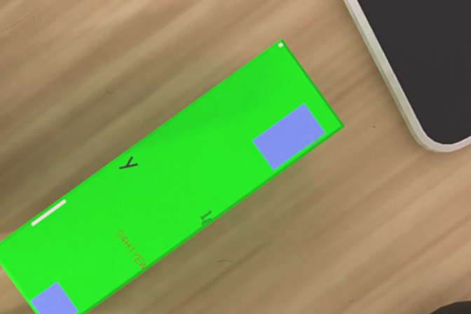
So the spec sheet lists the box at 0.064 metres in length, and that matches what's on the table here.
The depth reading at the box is 0.208 metres.
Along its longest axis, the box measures 0.064 metres.
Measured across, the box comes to 0.019 metres.
